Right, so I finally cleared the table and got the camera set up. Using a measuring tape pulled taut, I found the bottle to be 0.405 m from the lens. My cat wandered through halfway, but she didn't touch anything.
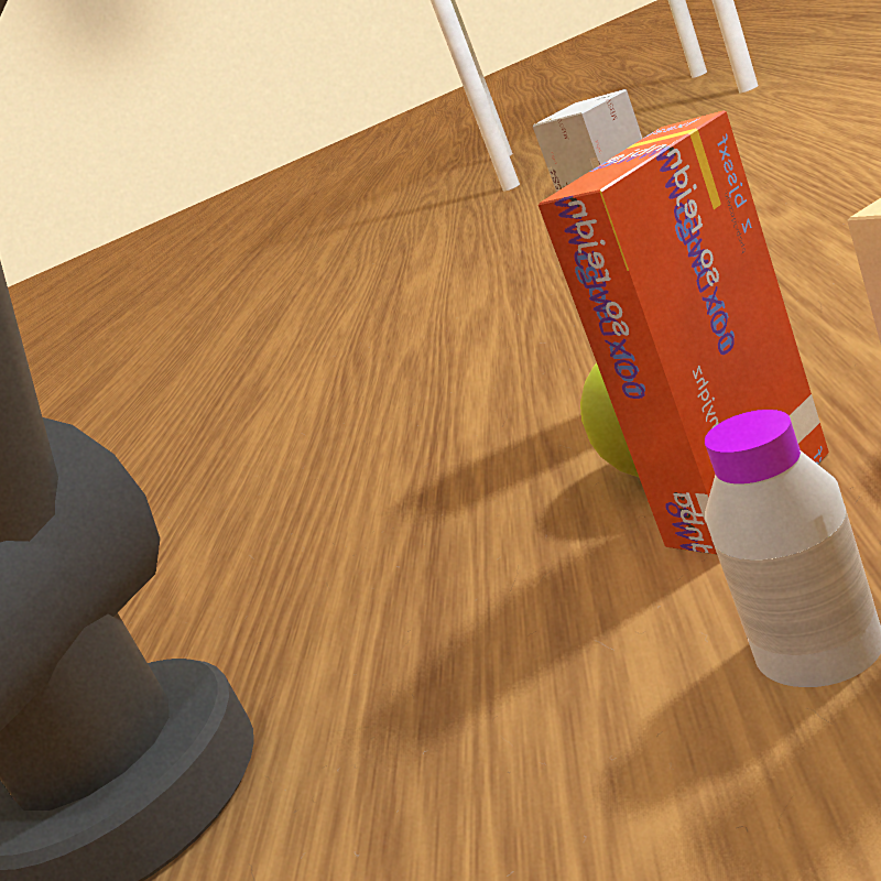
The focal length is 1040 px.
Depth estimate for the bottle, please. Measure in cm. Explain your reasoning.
Depth = 40.5 cm (your figure)
So the depth is 40.5 cm.
